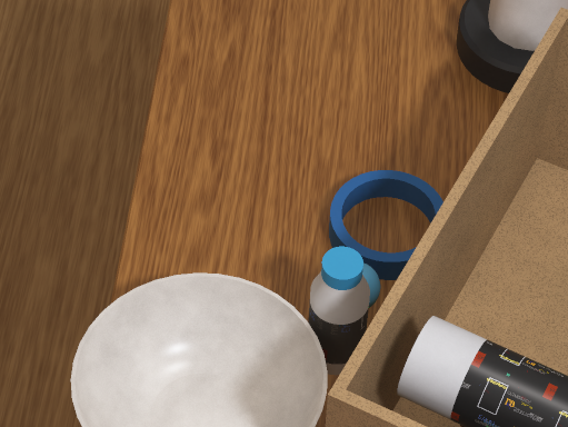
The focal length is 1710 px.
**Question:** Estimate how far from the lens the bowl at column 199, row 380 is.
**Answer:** 1.3m

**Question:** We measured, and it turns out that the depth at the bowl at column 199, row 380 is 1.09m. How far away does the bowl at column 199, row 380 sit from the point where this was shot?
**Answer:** 1.09m

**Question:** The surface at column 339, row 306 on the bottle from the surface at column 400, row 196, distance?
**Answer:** 0.17m

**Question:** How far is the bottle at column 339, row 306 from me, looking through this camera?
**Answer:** 1.04m

